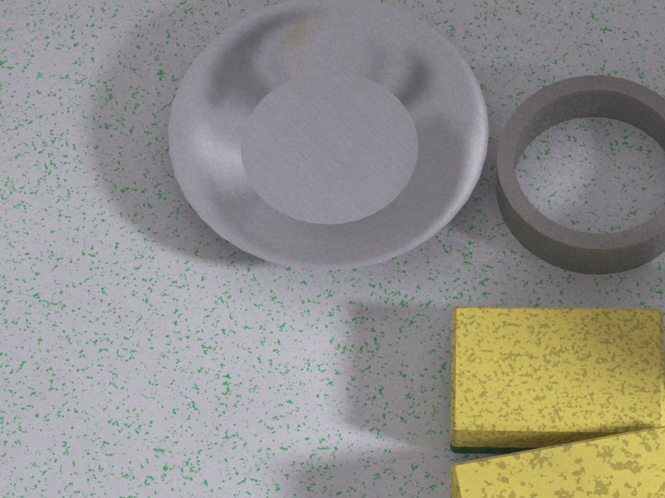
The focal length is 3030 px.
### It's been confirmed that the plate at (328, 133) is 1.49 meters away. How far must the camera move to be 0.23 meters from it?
It works out to 1.26 meters.

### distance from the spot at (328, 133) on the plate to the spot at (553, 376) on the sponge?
Straight line: 0.18 meters.

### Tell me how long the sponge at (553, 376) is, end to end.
It's 0.1 meters long.

